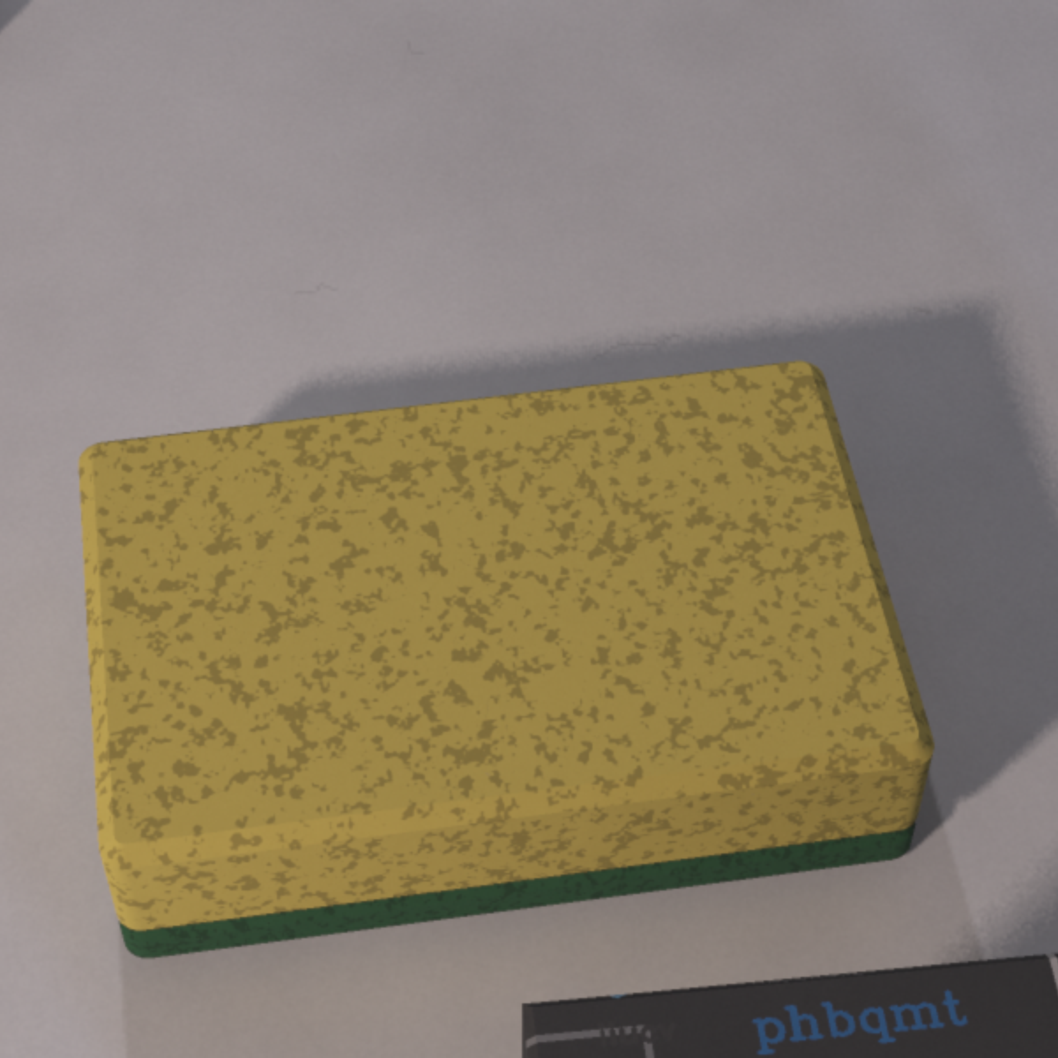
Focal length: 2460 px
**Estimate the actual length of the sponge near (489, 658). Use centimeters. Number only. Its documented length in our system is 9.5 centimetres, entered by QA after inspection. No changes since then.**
9.5

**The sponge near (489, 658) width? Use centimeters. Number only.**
6.5

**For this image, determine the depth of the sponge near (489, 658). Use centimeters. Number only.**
28.9

